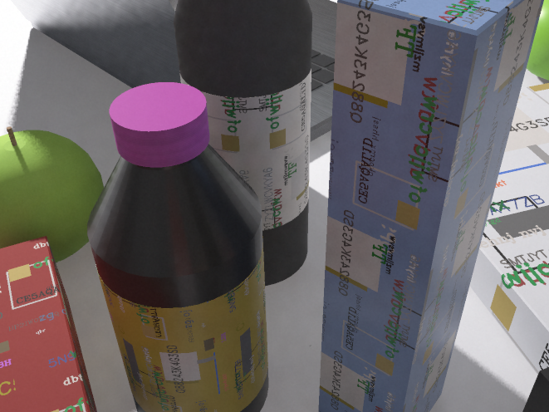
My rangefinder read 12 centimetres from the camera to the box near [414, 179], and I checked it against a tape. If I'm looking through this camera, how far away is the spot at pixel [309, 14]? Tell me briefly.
It's 18.9 centimetres away.
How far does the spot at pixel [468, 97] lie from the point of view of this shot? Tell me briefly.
That's 10.5 centimetres.
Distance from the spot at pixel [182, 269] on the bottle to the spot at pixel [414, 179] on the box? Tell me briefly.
It comes to 5.7 centimetres.
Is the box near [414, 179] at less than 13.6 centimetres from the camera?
yes
